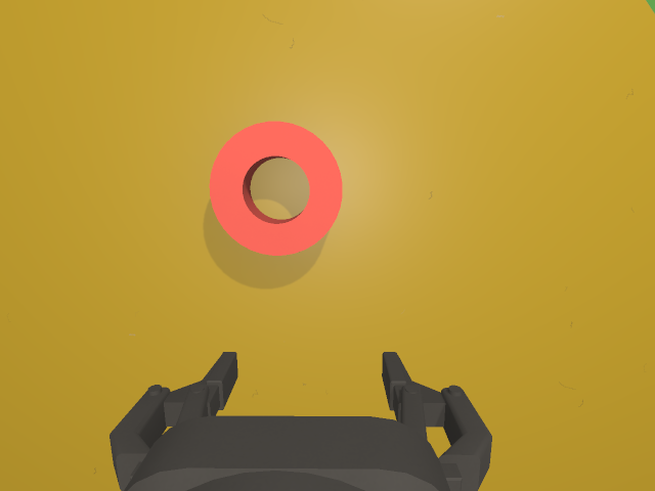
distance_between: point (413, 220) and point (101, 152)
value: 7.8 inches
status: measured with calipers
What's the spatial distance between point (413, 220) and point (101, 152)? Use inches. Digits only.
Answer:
7.8
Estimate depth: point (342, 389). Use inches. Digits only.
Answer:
10.5
